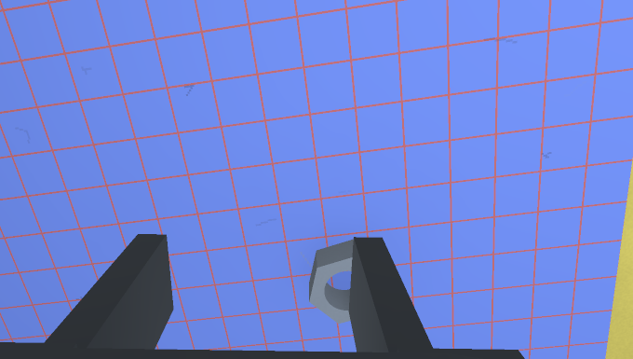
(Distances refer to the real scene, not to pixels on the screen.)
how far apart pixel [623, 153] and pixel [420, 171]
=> 5.3 cm.
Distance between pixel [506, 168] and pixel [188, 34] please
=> 9 cm.
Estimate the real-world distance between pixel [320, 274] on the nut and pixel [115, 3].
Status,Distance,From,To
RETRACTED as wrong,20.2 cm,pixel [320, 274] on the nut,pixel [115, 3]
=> 8.6 cm.
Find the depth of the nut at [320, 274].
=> 11.2 cm.
